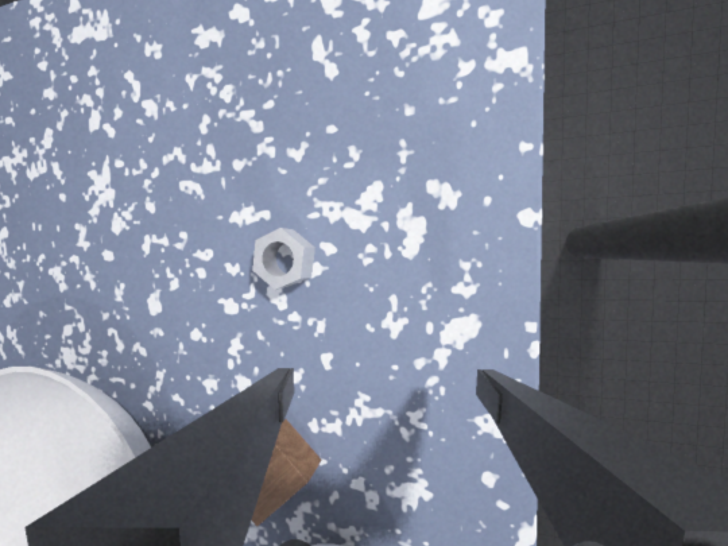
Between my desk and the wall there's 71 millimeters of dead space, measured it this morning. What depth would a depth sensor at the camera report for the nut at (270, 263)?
165 millimeters.
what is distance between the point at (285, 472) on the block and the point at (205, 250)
123 millimeters.
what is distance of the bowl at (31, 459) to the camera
216 millimeters.
